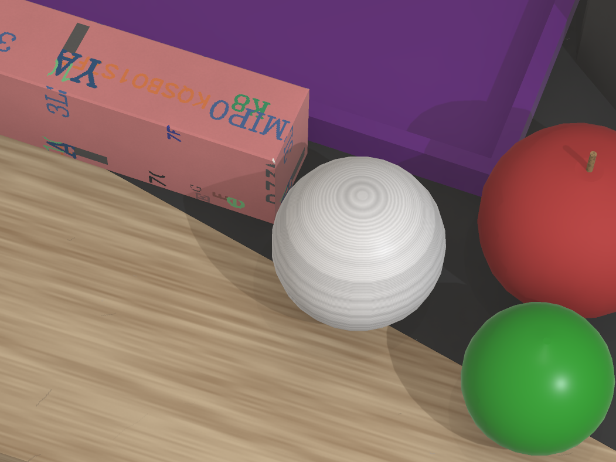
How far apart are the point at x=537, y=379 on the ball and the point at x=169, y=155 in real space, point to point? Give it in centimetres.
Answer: 17.9
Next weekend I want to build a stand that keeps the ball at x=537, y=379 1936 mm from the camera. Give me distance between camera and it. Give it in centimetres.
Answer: 66.4
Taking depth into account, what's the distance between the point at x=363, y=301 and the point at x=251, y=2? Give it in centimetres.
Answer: 18.5
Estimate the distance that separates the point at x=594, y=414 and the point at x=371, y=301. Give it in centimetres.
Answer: 9.1
